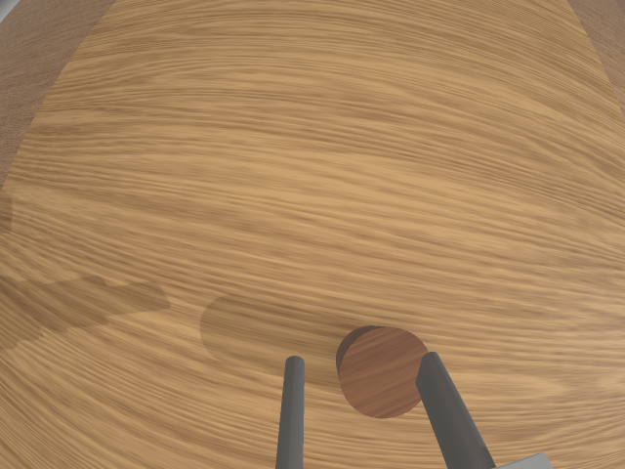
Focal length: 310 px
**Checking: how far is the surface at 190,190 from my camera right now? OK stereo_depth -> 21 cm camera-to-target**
21 cm from the camera.

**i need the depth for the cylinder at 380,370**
12.5 cm.

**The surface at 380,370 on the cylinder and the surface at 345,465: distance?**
I get 9 cm.

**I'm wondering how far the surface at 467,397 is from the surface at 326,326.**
Straight line: 10.4 cm.

